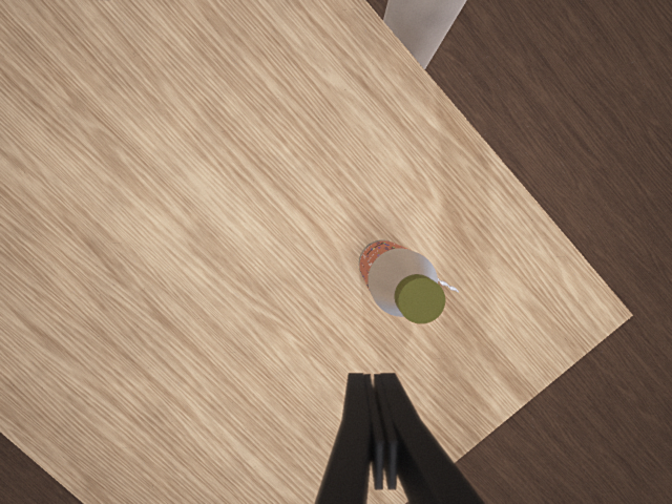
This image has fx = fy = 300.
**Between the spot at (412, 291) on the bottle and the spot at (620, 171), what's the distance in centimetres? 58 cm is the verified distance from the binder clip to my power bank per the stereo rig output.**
140.3 cm

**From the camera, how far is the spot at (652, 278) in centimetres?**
115.1 cm

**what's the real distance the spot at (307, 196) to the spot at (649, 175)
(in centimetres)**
144.4 cm

